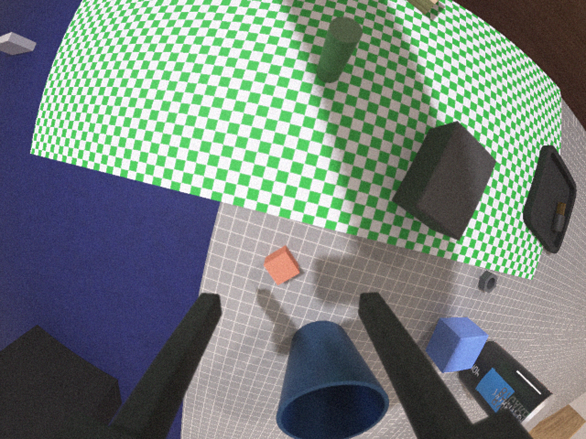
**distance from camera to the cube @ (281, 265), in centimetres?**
16.9 cm

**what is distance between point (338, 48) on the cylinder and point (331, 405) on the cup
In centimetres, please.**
24.3 cm

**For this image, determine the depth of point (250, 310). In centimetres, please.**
19.4 cm

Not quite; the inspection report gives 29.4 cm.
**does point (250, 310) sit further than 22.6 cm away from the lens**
yes

